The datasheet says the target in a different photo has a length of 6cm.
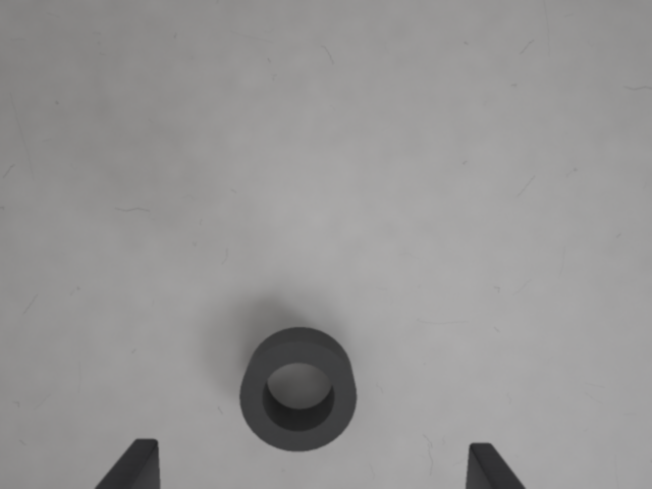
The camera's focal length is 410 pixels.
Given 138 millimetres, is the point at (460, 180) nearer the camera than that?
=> No.
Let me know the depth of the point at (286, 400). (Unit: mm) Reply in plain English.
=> Around 200 millimetres.
